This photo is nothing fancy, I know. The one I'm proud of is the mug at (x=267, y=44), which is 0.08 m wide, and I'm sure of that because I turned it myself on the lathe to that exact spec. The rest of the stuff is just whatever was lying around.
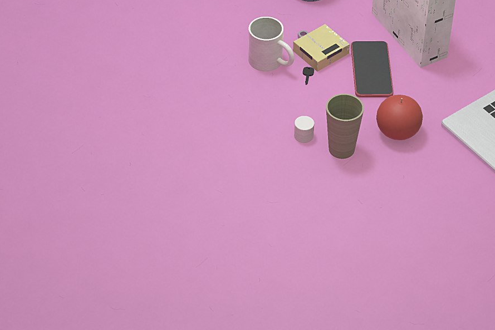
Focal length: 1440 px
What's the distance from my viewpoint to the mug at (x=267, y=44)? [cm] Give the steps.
Actual size ~ 8.0 cm, as given
Edges: (248, 43), (287, 43)
Apparent size = 287 - 248 = 39 px
Depth = focal length * actual size / apparent size = 1440 * 8.0 / 39 = 295.4 cm
